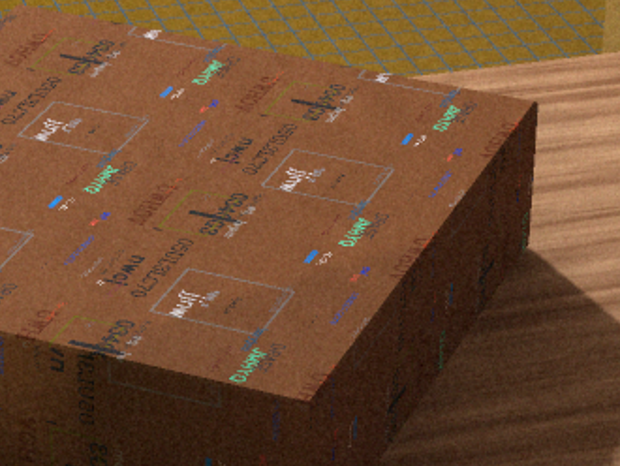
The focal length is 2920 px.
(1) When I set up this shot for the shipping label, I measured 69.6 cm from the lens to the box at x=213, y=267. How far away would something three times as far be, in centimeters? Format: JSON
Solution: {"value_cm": 208.8}
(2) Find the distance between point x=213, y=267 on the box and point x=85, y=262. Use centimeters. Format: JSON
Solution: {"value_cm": 3.1}
